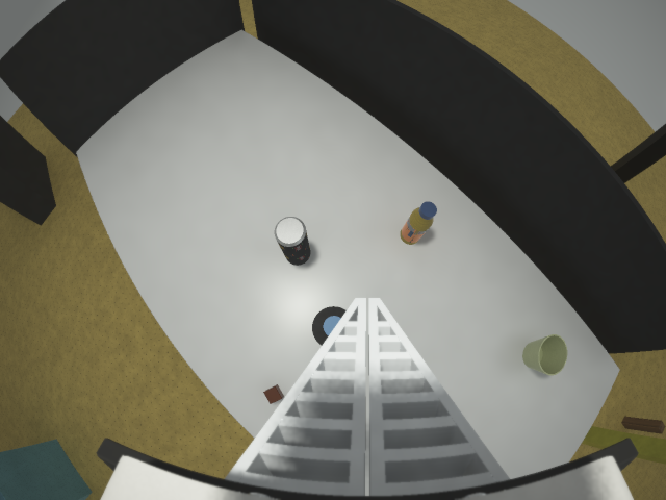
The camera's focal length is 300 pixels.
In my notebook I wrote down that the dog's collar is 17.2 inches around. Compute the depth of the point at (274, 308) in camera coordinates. ~22.9 inches
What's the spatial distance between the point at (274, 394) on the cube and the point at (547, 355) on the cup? ~23.6 inches
